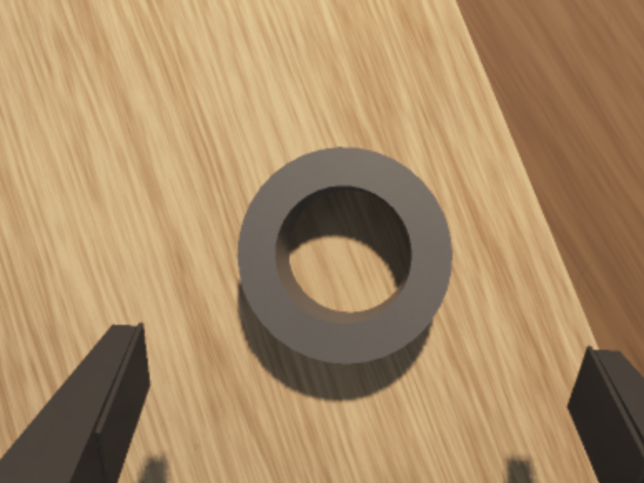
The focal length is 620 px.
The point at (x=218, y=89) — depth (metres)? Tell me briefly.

The camera sees the point at (x=218, y=89) at a depth of 0.168 m.

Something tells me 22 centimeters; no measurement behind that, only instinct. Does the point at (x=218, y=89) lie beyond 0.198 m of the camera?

no

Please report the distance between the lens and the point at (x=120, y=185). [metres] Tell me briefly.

The range from the camera to the point at (x=120, y=185) is 0.172 m.

